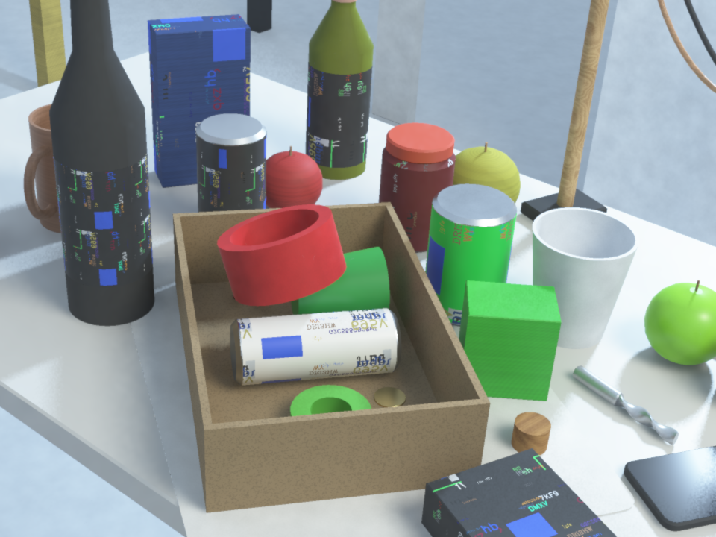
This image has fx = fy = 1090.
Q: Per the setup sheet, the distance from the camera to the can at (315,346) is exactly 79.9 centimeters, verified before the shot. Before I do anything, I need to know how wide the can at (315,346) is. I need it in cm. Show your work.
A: Distance ≈ 79.9 cm (as stated)
Edges: (313, 314), (318, 378)
Size in pixels = √((318 - 313)² + (378 - 314)²) = 64 px
Actual size = distance · size in pixels / focal length = 79.9 · 64 / 1090 = 4.7 cm
